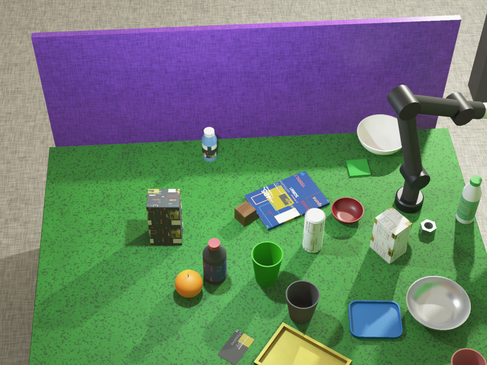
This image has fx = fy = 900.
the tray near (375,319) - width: 0.13 metres
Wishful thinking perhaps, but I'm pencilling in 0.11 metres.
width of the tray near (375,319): 0.13 metres
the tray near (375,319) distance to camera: 2.27 metres
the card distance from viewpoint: 2.21 metres
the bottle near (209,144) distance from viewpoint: 2.57 metres
